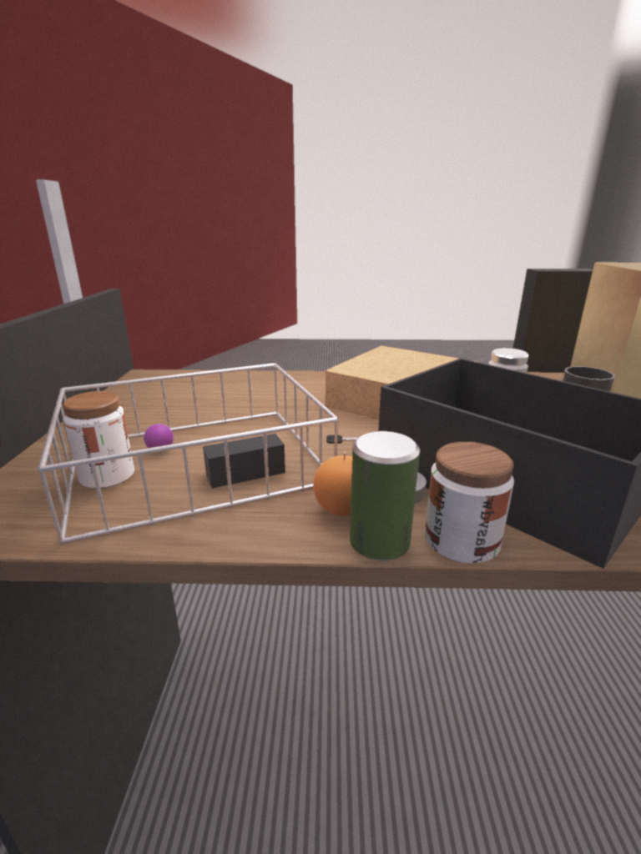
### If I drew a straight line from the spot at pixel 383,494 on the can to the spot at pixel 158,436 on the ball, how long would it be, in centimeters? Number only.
38.5

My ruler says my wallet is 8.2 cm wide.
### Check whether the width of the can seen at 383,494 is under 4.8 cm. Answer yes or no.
no

